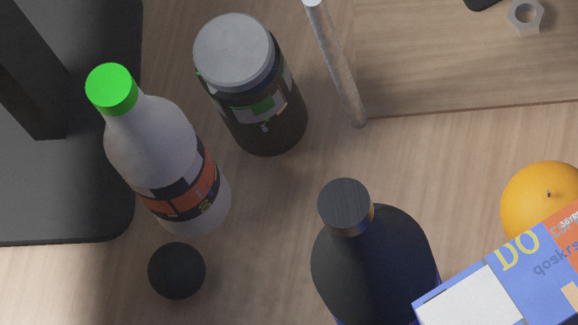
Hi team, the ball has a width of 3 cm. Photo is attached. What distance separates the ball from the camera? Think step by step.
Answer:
Actual size = 3.0 cm (from the question)
Edge pixels: (147, 270), (205, 270)
Size in pixels = 205 - 147 = 58 px
Focal length: about 1660 px
Distance = focal length * actual size / size in pixels = 1660 * 3.0 / 58 = 85.9 cm
